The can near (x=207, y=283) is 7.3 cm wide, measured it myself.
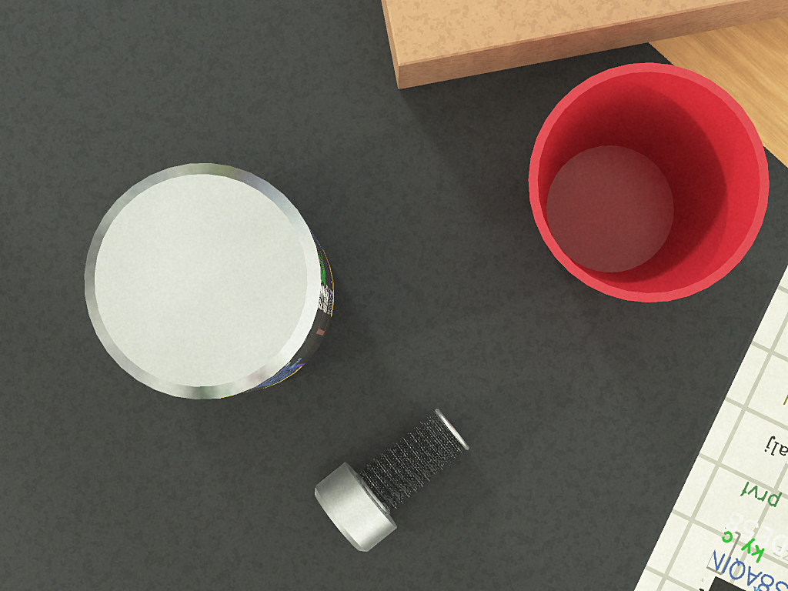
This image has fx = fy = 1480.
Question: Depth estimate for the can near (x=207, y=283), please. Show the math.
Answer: Real size = 7.3 cm (from the question)
Edges: (105, 347), (304, 222)
Size in pixels = sqrt((304 - 105)^2 + (347 - 222)^2) = 235 px
Depth = focal length * real size / size in pixels = 1480 * 7.3 / 235 = 46.0 cm
